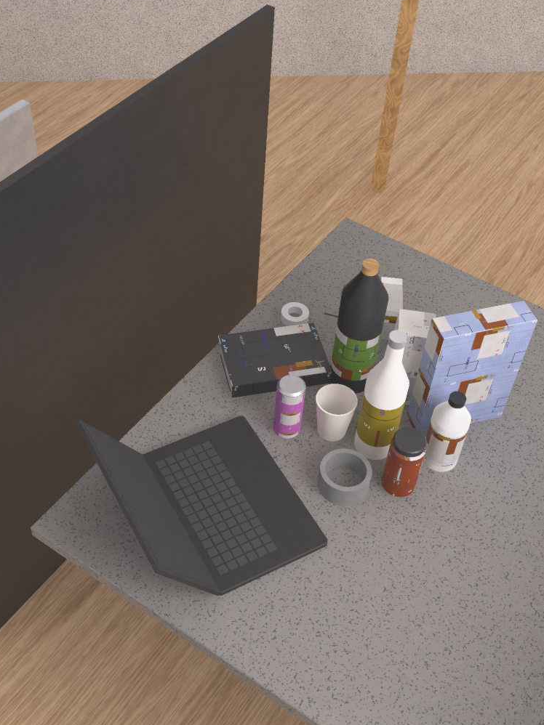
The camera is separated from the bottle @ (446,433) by 1.69 meters.
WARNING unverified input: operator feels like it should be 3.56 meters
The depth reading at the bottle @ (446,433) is 1.69 meters.
